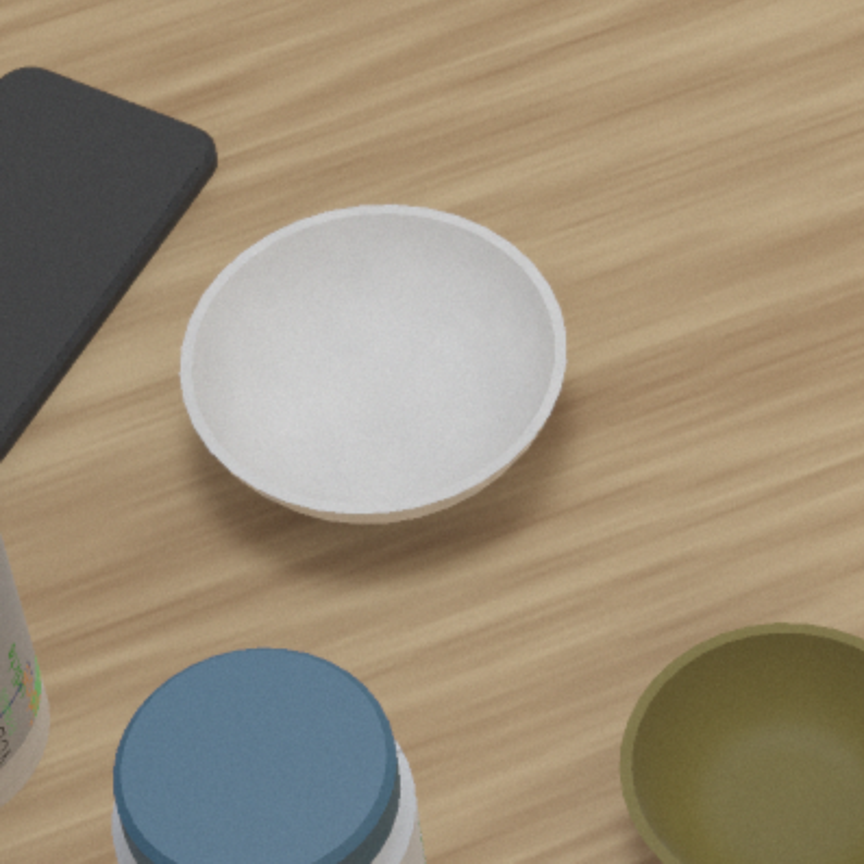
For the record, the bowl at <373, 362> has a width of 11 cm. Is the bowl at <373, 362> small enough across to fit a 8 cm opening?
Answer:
no
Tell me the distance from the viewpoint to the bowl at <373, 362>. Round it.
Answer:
118 cm
